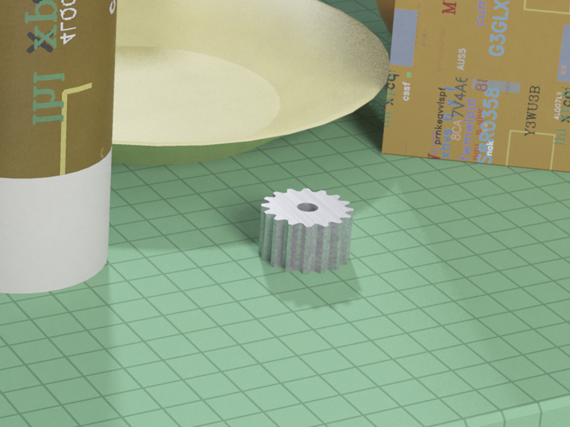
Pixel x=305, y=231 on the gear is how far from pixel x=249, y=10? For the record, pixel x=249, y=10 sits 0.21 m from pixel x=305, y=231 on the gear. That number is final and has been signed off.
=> 0.21 m
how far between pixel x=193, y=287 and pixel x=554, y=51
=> 0.18 m
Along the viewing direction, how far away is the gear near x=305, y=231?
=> 0.77 m
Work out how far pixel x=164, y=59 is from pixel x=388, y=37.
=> 0.11 m
